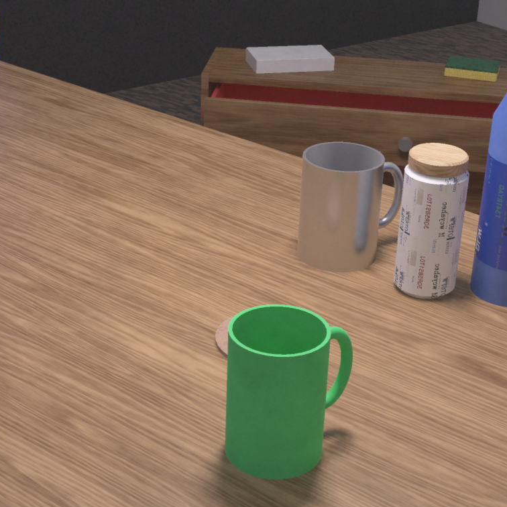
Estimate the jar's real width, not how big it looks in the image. For the jar, the width is 61 mm.
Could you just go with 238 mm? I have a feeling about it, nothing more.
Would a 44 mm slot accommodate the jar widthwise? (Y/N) N
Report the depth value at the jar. Relative to the camera, the jar sits at a depth of 1098 mm.
